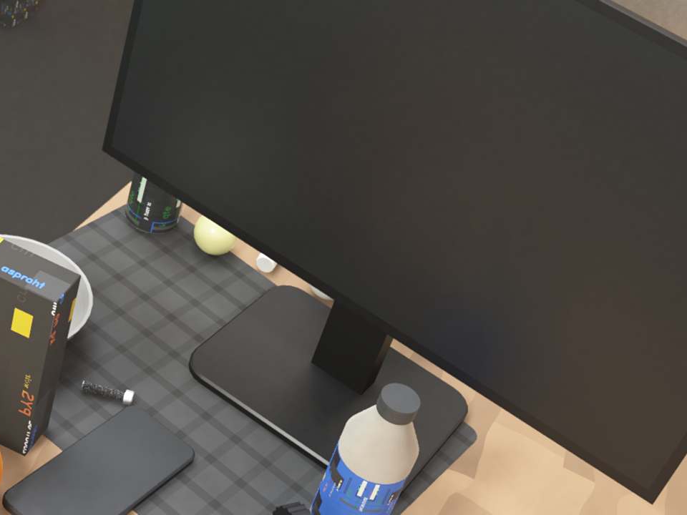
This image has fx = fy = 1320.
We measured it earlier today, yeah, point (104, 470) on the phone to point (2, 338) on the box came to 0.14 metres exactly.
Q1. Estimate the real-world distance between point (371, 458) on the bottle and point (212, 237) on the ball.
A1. I get 0.352 metres.

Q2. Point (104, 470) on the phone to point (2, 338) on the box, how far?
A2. That's given as 0.14 metres.

